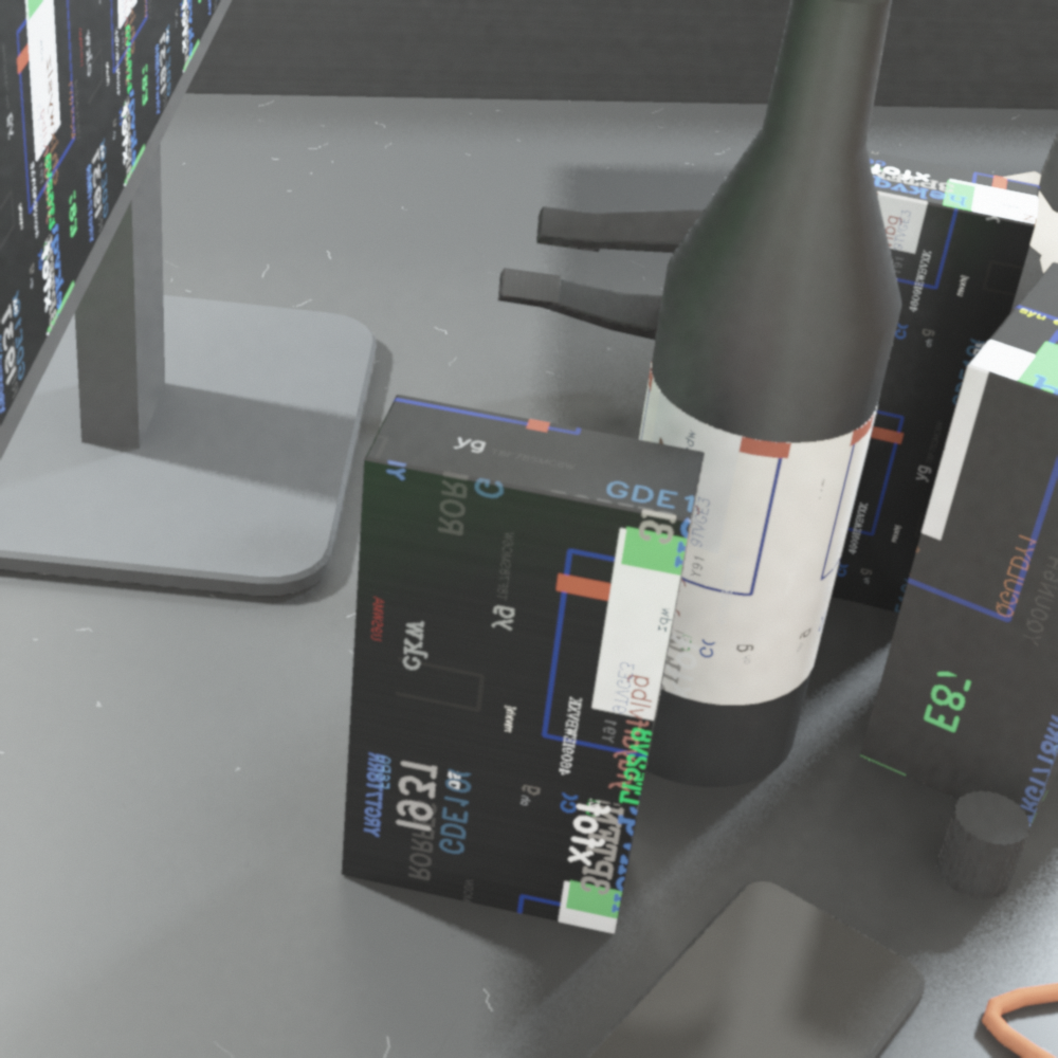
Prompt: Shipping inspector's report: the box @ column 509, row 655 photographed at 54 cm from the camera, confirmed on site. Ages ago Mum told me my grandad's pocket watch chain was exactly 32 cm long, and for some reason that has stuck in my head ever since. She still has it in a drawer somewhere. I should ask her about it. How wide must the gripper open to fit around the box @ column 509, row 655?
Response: Approx. 9.3 cm

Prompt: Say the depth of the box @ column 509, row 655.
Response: 54 cm

